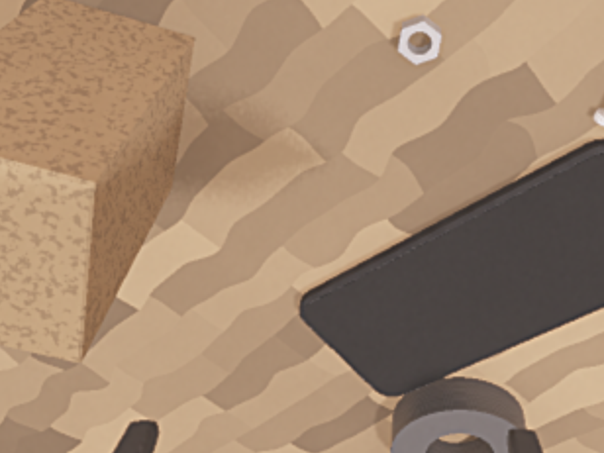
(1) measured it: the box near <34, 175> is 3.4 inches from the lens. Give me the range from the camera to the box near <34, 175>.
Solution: 3.4 inches
